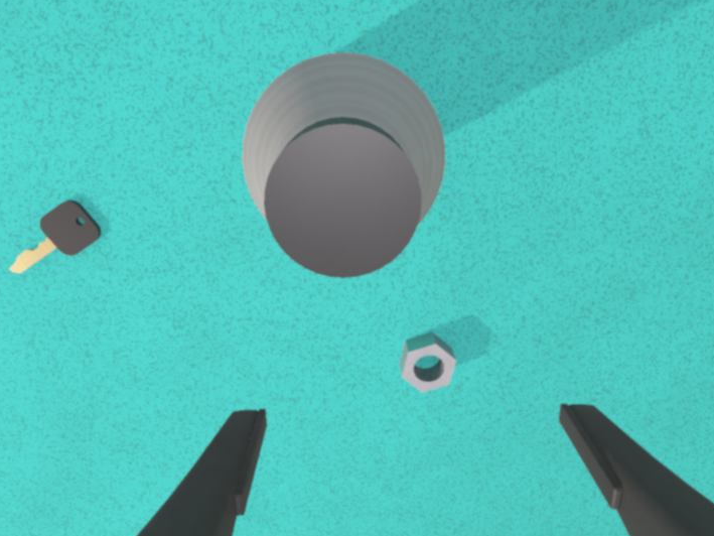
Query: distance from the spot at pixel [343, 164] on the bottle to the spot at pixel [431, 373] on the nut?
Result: About 20.9 centimeters
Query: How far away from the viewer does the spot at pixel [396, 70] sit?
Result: About 13.7 centimeters
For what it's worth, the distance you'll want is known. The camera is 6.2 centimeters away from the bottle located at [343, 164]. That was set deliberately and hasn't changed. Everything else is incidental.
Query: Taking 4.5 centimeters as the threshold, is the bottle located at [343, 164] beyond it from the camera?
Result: Yes
